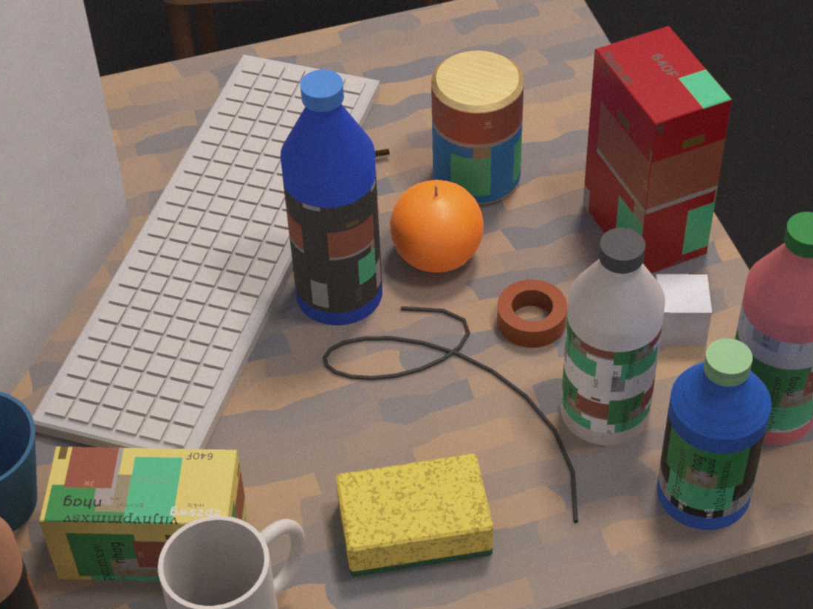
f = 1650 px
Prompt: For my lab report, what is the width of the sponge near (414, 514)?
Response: About 2.8 inches

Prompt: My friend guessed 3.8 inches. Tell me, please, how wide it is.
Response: About 2.8 inches

